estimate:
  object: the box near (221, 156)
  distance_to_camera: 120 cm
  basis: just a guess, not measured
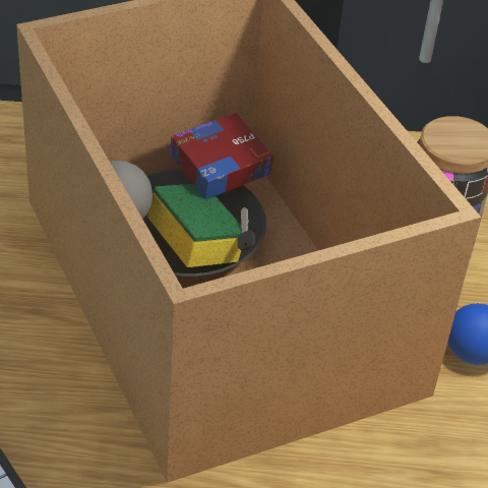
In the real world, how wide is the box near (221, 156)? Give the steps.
Distance from the camera ≈ 124.2 cm
Edges: (182, 170), (259, 140)
Apparent size = √((259 − 182)² + (170 − 140)²) = 83 px
Focal length ≈ 1250 px
Actual size = distance from the camera × apparent size ÷ focal length = 124.2 × 83 ÷ 1250 = 8.2 cm
